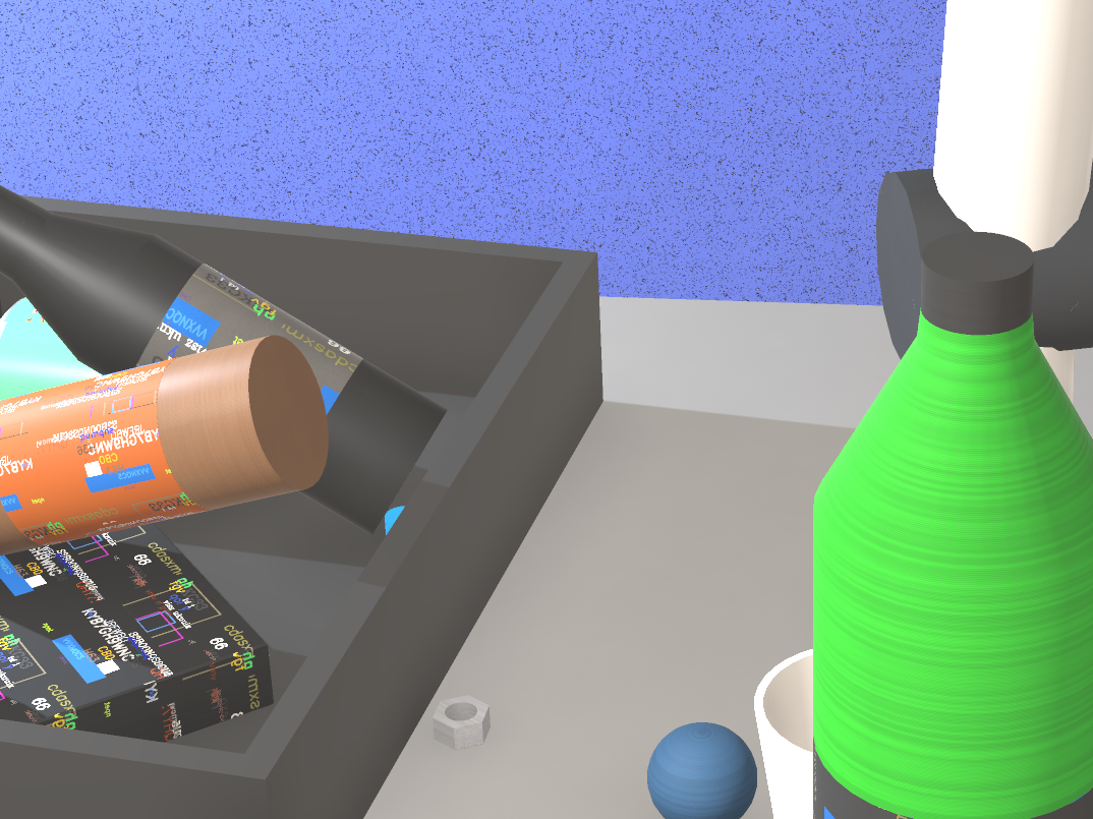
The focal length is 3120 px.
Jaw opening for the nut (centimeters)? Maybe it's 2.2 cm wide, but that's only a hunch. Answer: approx. 2.1 cm
